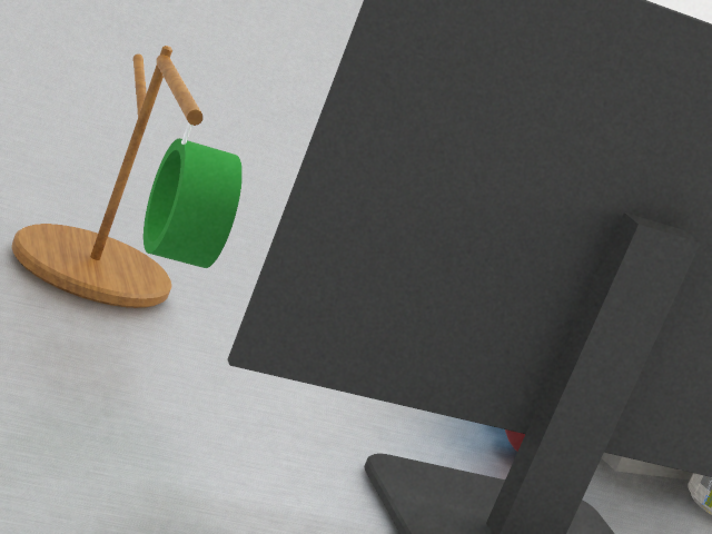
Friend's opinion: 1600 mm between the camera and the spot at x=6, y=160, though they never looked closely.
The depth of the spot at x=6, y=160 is 1711 mm.
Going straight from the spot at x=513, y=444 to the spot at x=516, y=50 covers 451 mm.
